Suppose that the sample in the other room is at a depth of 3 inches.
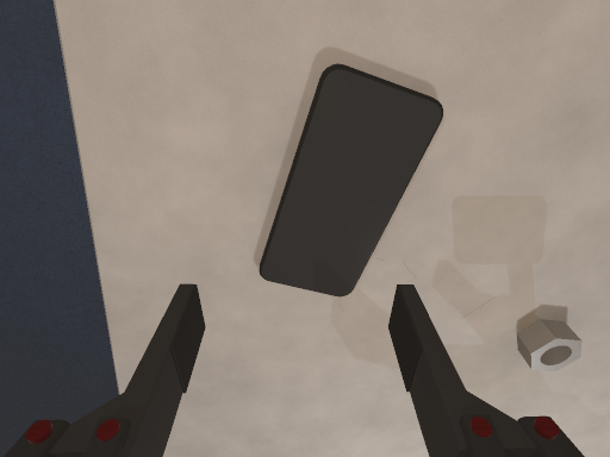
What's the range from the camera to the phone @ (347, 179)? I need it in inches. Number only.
8
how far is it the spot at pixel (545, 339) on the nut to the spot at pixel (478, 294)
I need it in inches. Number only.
3
